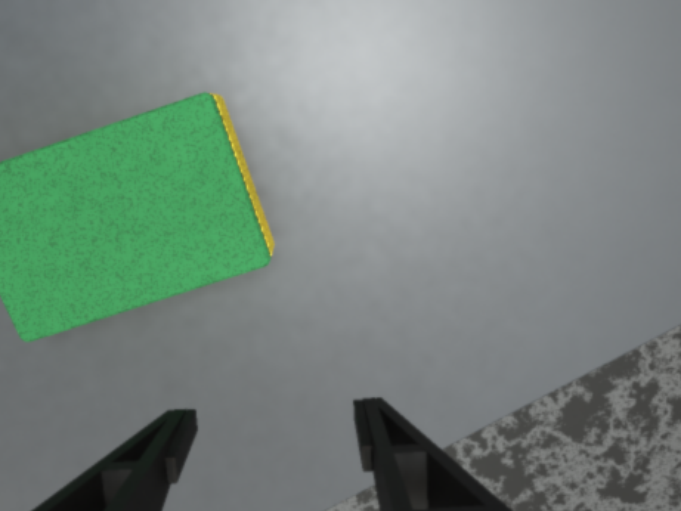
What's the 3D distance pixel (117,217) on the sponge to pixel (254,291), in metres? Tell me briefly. Around 0.071 m.
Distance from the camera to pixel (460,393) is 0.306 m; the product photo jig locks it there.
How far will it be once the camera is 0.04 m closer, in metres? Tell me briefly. That comes to 0.266 m.
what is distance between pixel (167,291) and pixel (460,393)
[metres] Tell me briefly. It comes to 0.153 m.
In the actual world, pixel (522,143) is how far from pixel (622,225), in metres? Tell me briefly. Straight line: 0.063 m.
